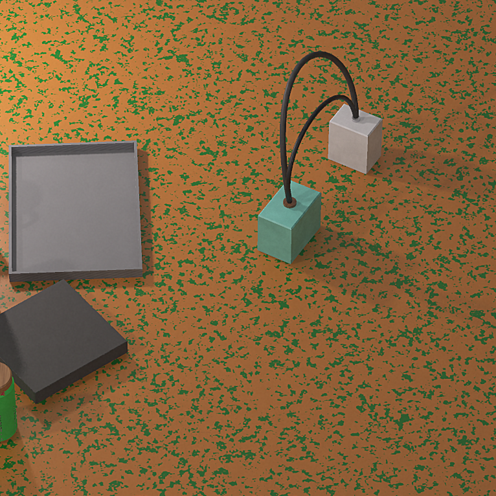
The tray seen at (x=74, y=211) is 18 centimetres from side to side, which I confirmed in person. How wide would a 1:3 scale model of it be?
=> 6 centimetres
